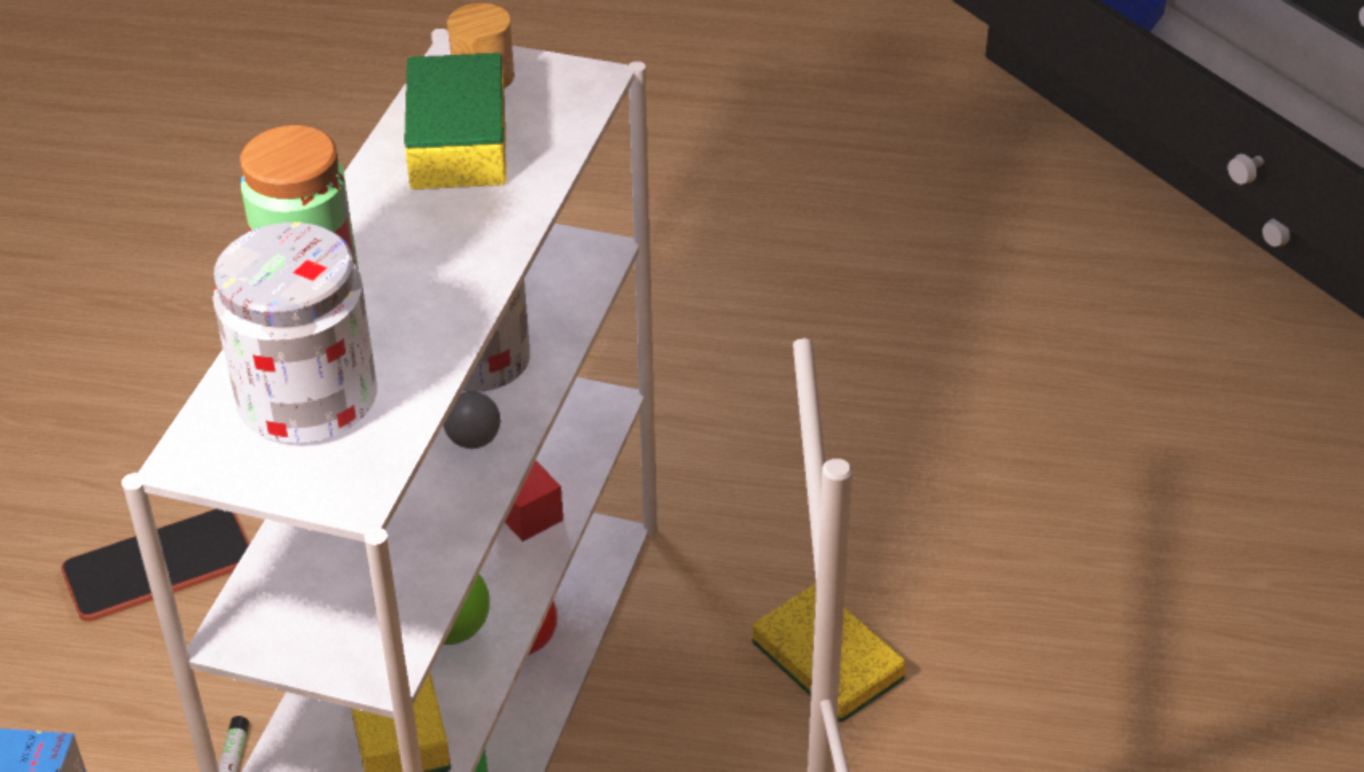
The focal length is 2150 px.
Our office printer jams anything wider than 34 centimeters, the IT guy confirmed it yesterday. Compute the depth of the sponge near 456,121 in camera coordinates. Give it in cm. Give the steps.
Real size ≈ 6.6 cm
Edge pixels: (403, 122), (503, 119)
Size in the image = sqrt((503 - 403)^2 + (122 - 119)^2) = 100 px
Distance = focal length * real size / size in the image = 2150 * 6.6 / 100 = 141.9 cm
